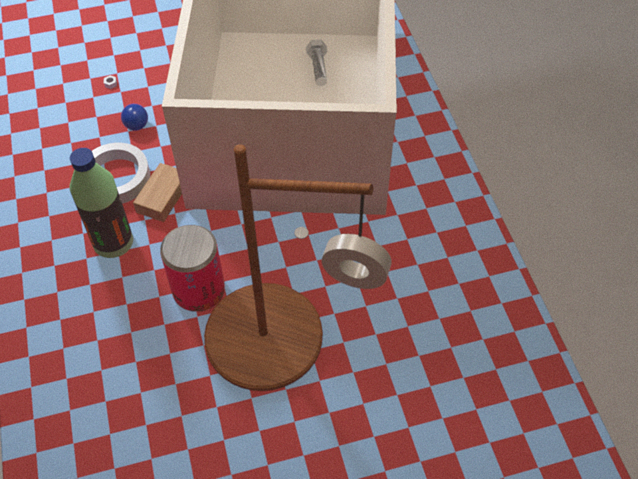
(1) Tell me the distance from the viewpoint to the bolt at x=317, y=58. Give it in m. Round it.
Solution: 1.38 metres.
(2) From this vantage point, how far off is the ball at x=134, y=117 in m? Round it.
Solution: 1.29 metres.
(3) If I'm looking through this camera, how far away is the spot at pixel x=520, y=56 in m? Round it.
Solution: 2.49 metres.
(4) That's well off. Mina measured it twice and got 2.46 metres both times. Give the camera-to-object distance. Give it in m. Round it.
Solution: 2.46 metres.
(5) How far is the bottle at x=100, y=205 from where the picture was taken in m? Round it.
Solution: 1.07 metres.
